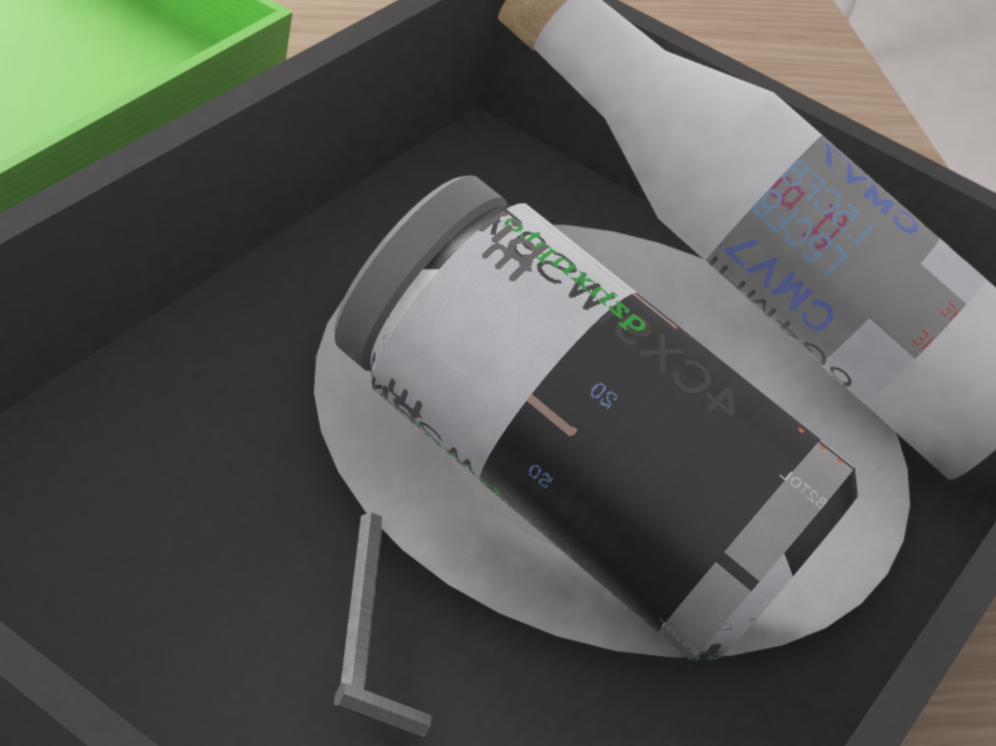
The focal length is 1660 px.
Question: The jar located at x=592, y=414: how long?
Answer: 150 millimeters.

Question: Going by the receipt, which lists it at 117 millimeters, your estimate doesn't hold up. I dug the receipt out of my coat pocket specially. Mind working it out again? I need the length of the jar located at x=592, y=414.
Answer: 117 millimeters.

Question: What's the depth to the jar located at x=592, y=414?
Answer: 362 millimeters.

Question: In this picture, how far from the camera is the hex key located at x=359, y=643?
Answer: 374 millimeters.

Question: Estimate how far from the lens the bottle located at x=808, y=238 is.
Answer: 441 millimeters.

